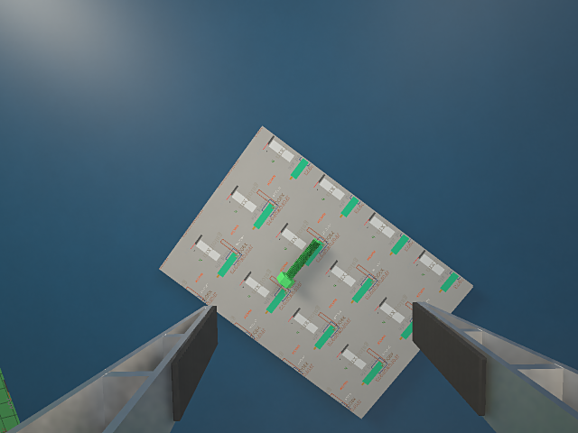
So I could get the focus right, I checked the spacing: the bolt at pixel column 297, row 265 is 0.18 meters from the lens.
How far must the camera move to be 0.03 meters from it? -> 0.15 meters
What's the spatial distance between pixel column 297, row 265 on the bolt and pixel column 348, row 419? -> 0.123 meters
